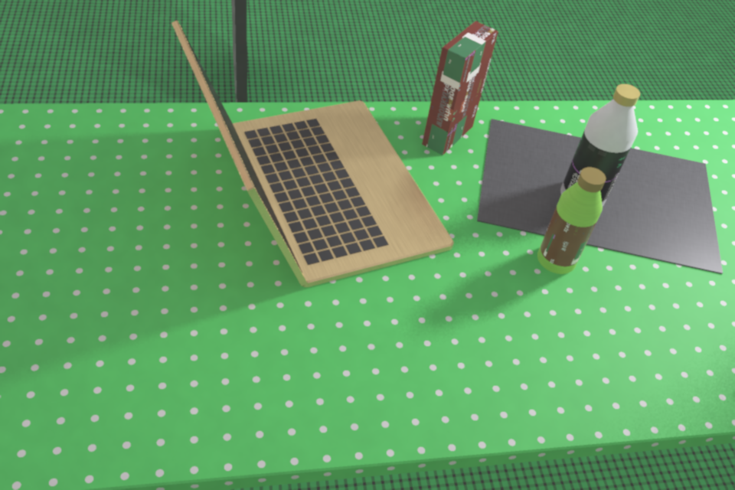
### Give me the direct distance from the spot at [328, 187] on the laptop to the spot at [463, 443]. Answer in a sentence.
A straight line from the spot at [328, 187] on the laptop to the spot at [463, 443] would be 40 centimeters long.

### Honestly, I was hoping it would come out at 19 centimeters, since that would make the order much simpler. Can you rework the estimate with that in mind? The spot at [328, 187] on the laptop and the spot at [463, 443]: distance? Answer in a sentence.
The straight-line distance between the spot at [328, 187] on the laptop and the spot at [463, 443] is 40 centimeters.

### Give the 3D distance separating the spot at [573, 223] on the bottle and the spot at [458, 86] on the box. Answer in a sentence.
The direct distance between the spot at [573, 223] on the bottle and the spot at [458, 86] on the box works out to 25.1 centimeters.

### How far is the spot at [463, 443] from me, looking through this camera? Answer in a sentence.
The distance from the camera to the spot at [463, 443] is 83.7 centimeters.

